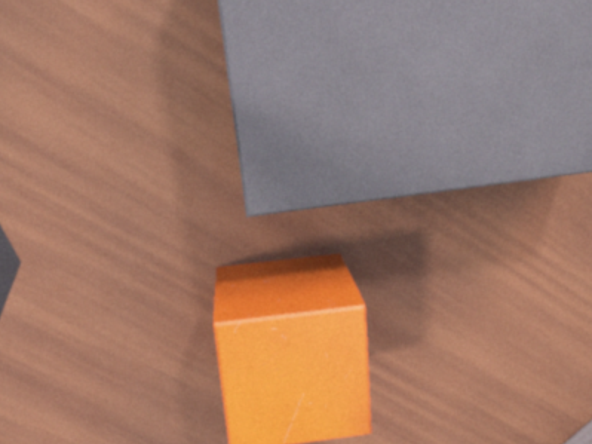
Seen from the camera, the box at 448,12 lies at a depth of 0.17 m.
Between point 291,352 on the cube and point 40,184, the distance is 0.11 m.
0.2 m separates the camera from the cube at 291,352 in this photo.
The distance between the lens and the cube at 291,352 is 0.2 m.
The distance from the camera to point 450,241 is 0.25 m.
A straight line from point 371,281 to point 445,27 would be 0.11 m long.
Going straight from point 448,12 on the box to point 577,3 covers 0.04 m.
